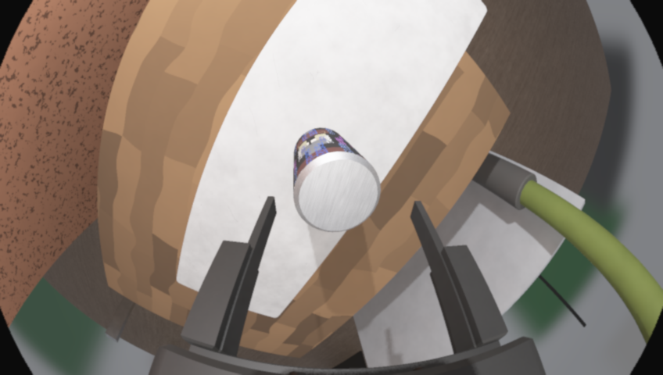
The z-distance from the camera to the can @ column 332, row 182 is 15 cm.
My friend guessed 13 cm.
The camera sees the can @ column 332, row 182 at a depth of 15 cm.
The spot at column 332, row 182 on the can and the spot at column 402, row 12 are 24 cm apart.
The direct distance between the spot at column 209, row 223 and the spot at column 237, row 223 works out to 4 cm.
